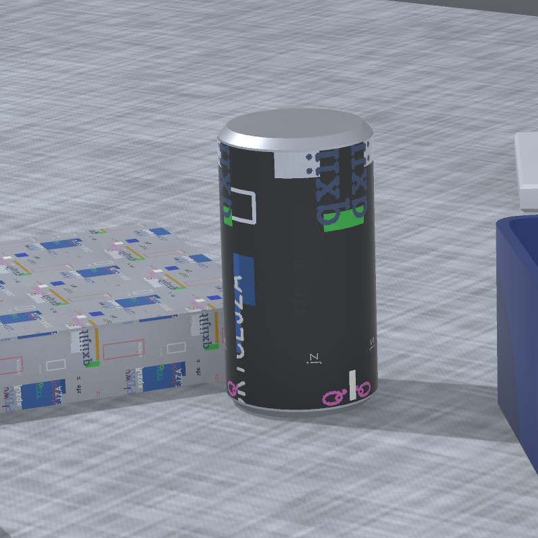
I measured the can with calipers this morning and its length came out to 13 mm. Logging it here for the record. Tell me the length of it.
That 13 mm doesn't fit this picture. I'd estimate 13cm.
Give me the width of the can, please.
Approximately 6cm.
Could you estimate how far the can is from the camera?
Roughly 126cm from the viewpoint.
